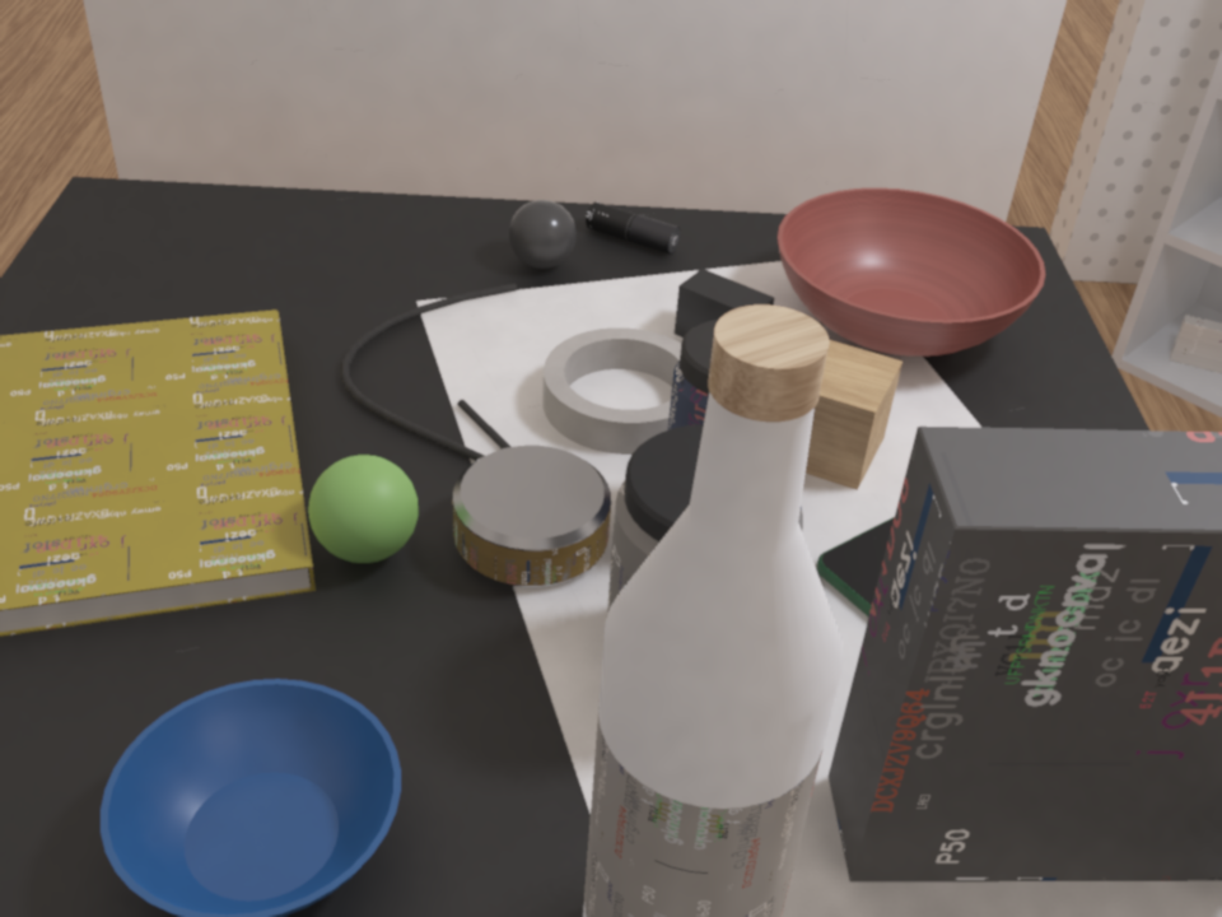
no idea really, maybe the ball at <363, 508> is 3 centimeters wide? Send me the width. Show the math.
Distance ≈ 67.2 cm
Opposite edges: (325, 547), (402, 470)
Size in pixels = √((402 - 325)² + (547 - 470)²) = 109 px
Focal length ≈ 1300 px
Actual size = distance × size in pixels / focal length = 67.2 × 109 / 1300 = 5.6 cm
